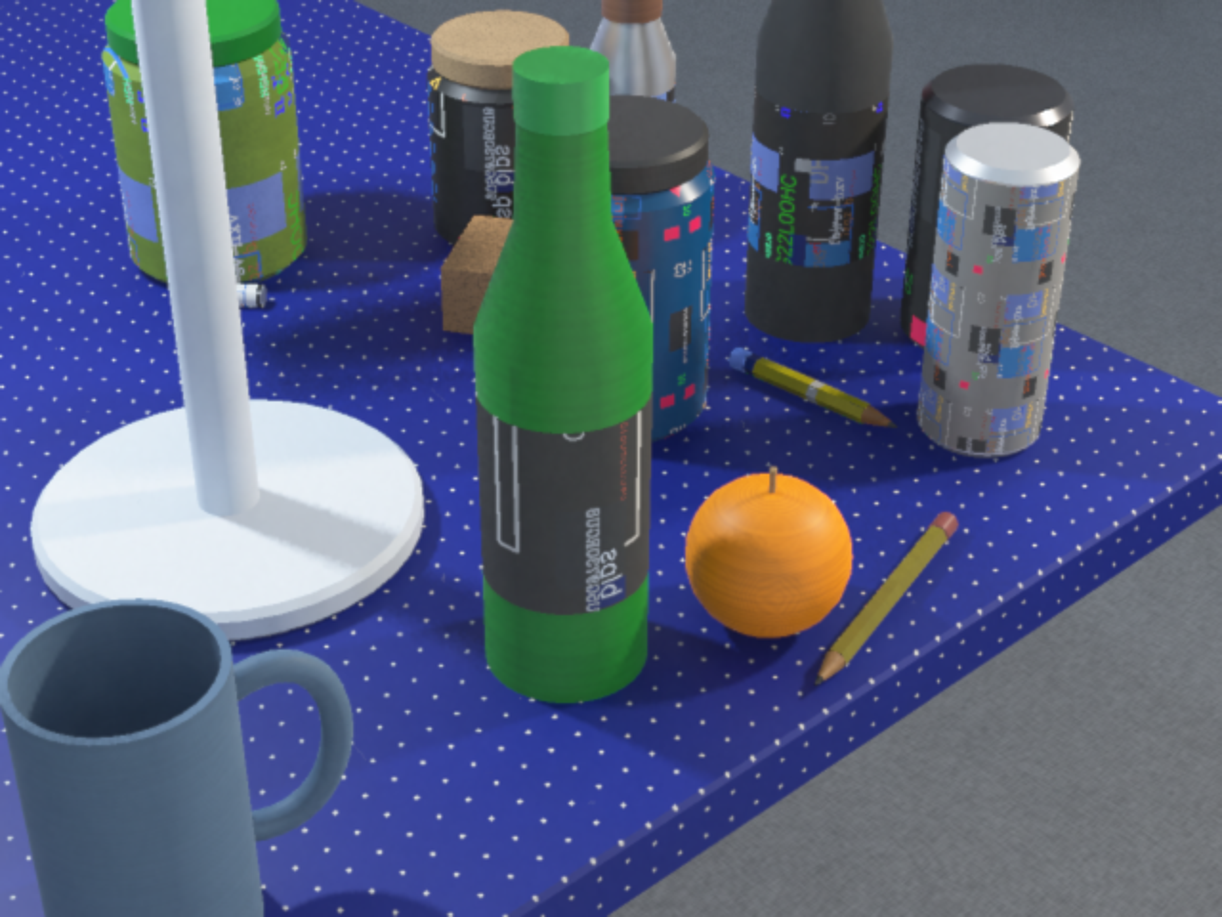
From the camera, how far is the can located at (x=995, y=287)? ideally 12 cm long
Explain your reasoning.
Physical span ≈ 13.9 cm
Endpoints: (969, 456), (1017, 125)
Apparent span = √((1017 - 969)² + (456 - 125)²) = 334 px
Focal length ≈ 2010 px
Depth = focal length · physical span / apparent span = 2010 · 13.9 / 334 = 83.6 cm
